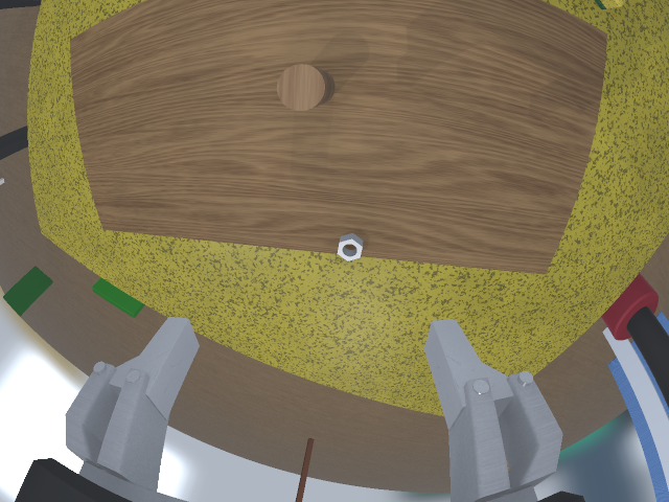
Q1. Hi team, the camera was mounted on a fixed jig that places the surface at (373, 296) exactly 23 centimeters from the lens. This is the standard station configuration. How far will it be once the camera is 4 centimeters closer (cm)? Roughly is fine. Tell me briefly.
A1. It works out to 19 centimeters.

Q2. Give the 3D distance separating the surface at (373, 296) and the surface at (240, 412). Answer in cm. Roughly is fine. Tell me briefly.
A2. It comes to 213 centimeters.

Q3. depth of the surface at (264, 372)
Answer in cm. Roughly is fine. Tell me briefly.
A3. The depth is 143 centimeters.

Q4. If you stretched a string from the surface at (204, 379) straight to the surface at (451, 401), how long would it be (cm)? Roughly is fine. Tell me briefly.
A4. It comes to 197 centimeters.

